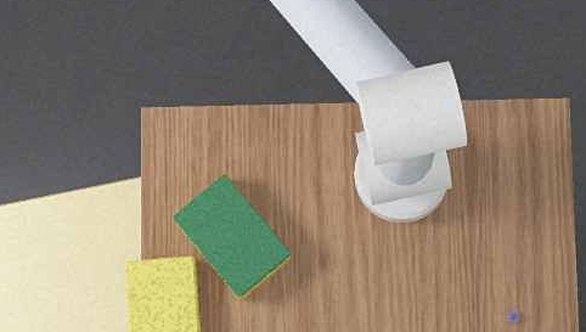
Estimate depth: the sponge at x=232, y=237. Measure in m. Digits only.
1.89
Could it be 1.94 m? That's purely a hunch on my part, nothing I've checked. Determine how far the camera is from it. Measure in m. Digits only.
1.89
